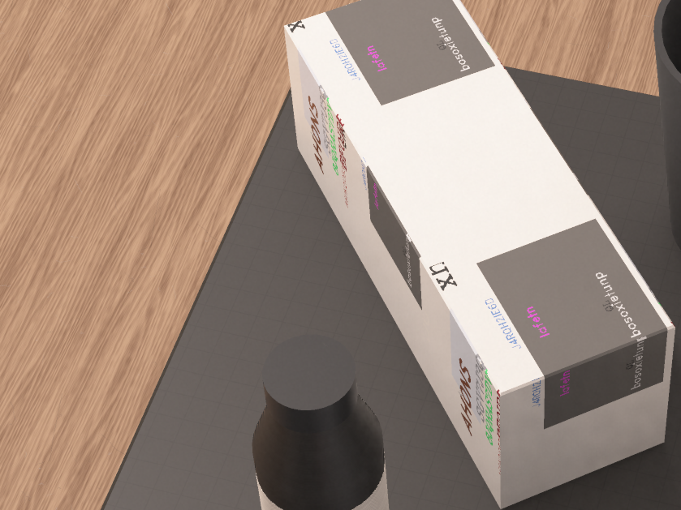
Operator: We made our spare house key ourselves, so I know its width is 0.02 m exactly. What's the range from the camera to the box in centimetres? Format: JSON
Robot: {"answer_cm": 81.8}
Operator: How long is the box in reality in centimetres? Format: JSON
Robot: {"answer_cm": 21.3}
